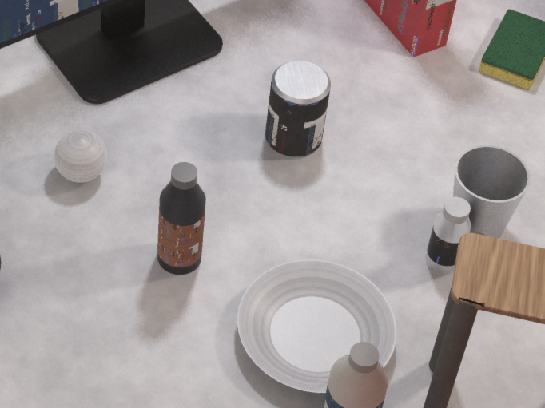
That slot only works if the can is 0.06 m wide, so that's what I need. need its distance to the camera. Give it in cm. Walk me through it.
Actual size ≈ 7.2 cm
Endpoints: (269, 104), (325, 113)
Apparent size = √((325 − 269)² + (113 − 104)²) = 57 px
Focal length ≈ 1490 px
Distance from the camera = focal length × actual size ÷ apparent size = 1490 × 7.2 ÷ 57 = 188.2 cm
